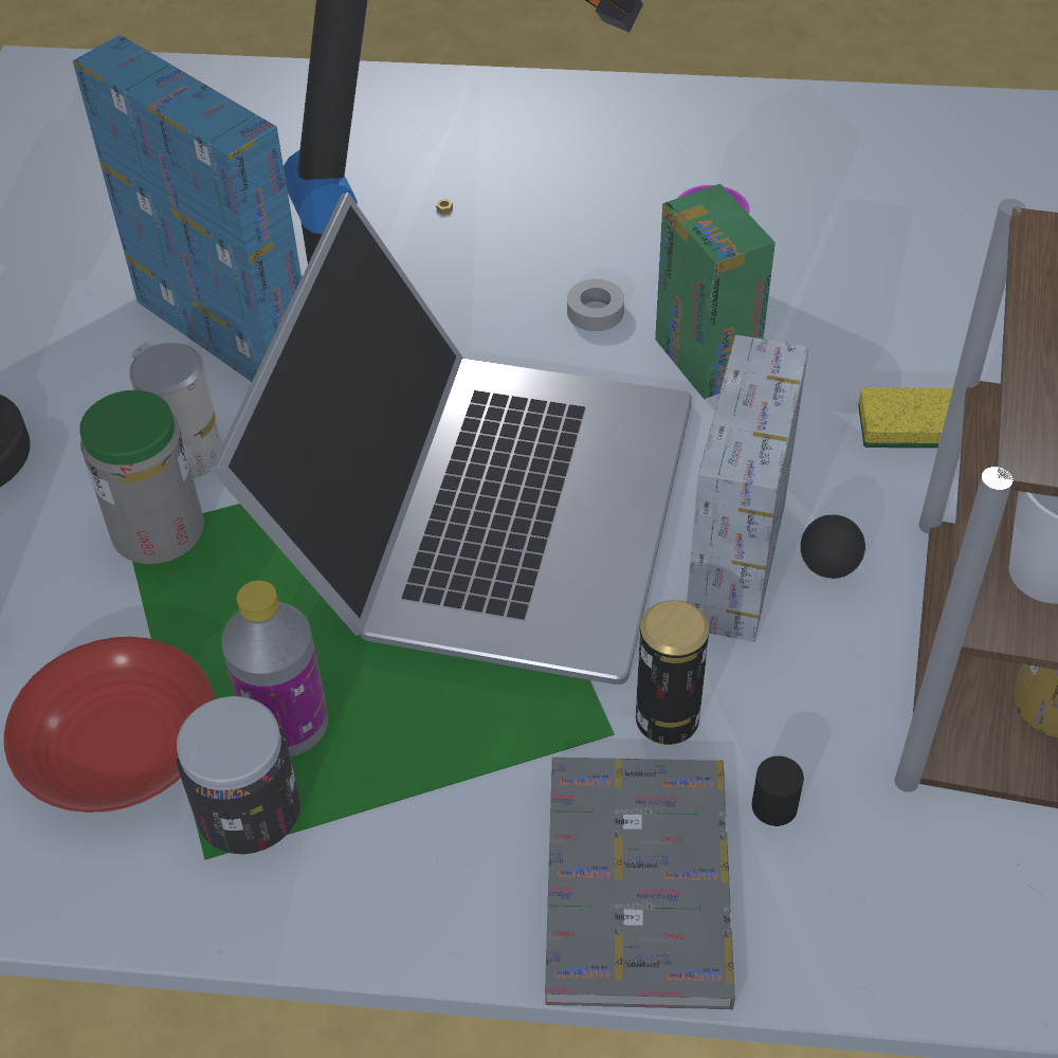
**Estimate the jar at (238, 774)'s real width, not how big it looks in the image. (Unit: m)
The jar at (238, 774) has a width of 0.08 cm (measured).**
It looks closer to 0.08 metres, so I'd double-check that 0.08 cm.

